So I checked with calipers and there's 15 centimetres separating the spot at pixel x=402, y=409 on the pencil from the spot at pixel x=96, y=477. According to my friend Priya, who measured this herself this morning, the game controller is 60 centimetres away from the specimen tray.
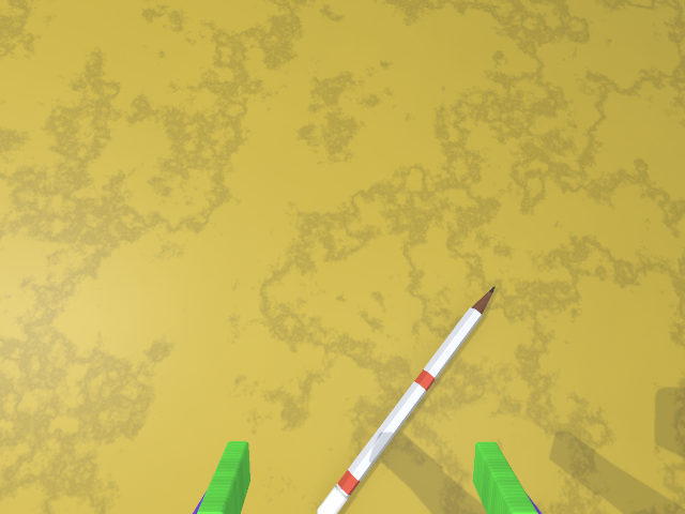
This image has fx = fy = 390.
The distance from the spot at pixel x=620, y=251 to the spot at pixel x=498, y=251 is 7.8 centimetres.
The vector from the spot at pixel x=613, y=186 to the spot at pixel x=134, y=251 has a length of 29.4 centimetres.
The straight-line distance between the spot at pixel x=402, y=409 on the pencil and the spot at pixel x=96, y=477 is 15 centimetres.
